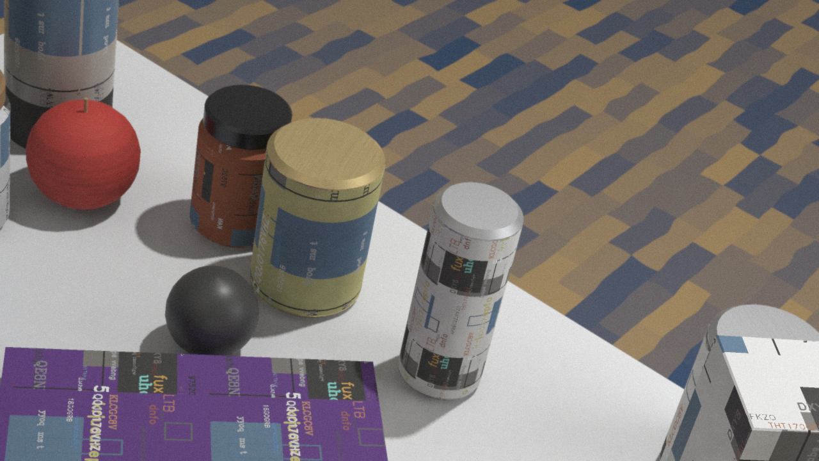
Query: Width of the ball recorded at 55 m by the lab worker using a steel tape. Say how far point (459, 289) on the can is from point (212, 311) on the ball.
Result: about 147 millimetres
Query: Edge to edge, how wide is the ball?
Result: 55 m can't be right. It looks like about 55 millimetres.
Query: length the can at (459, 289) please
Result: about 139 millimetres
